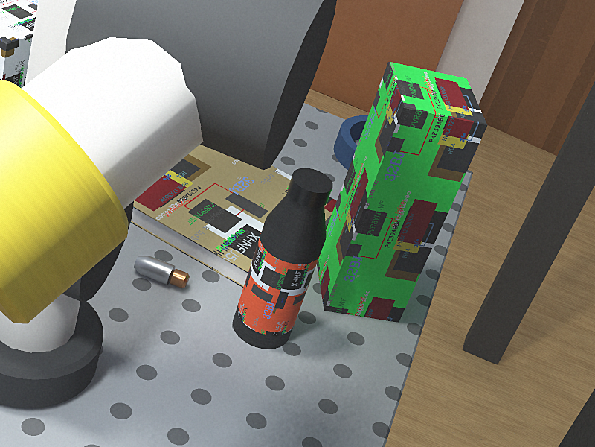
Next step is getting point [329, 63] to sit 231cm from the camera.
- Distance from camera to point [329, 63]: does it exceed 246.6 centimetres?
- Yes
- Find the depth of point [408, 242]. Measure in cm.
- Approximately 80.6 centimetres
